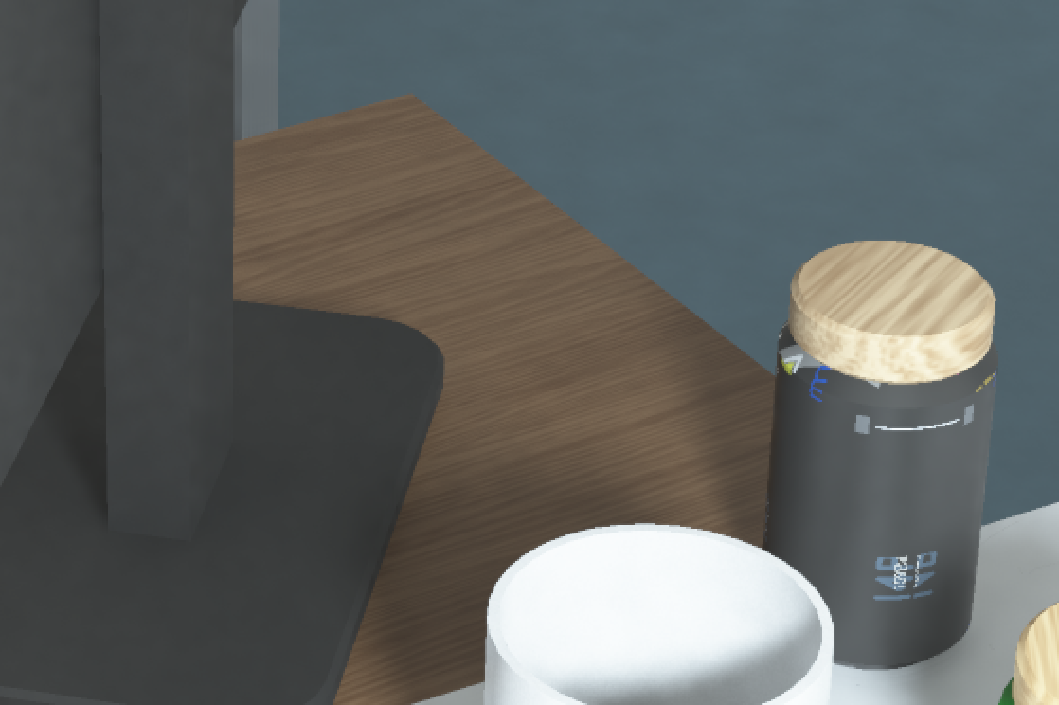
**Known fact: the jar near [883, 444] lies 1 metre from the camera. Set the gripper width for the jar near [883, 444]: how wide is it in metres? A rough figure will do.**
0.05

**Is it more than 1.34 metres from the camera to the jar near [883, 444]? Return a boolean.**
False

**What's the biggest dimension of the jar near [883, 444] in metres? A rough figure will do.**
0.11

